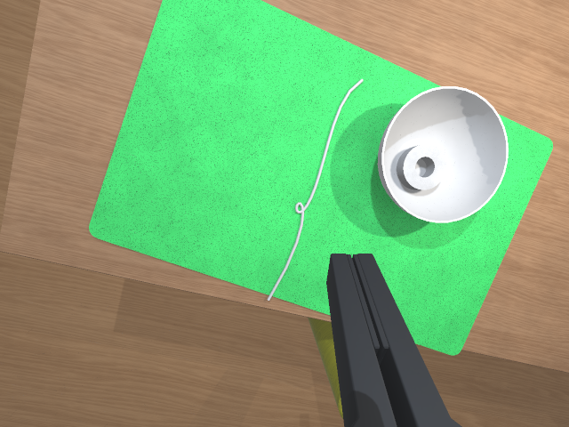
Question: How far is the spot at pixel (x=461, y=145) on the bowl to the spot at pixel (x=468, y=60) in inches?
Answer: 5.7

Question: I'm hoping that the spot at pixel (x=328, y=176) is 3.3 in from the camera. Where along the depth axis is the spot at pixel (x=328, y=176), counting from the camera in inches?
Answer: 15.1

